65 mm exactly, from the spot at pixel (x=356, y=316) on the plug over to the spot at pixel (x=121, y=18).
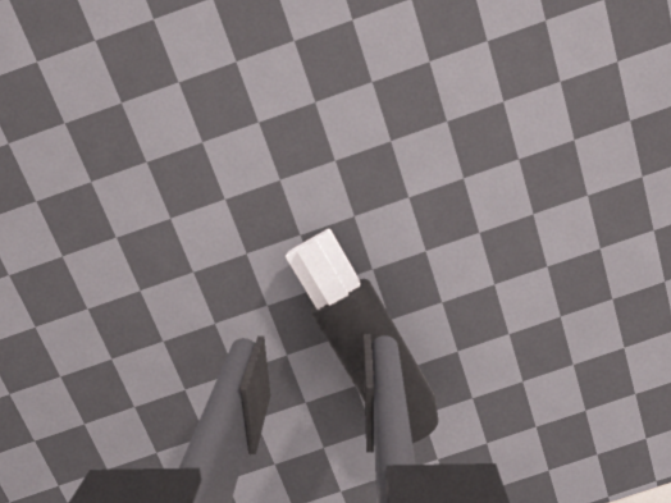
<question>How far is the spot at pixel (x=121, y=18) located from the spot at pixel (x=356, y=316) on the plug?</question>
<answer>65 mm</answer>
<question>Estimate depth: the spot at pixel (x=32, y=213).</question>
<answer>93 mm</answer>
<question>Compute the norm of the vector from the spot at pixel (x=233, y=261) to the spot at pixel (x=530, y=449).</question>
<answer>73 mm</answer>
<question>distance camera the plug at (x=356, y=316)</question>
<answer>84 mm</answer>
